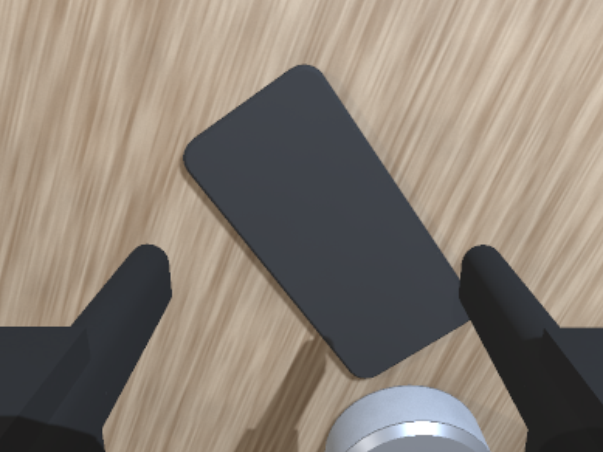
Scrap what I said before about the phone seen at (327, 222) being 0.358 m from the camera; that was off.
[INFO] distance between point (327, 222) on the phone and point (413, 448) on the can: 0.114 m.
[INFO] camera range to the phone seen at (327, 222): 0.241 m.
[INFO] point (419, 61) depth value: 0.224 m.
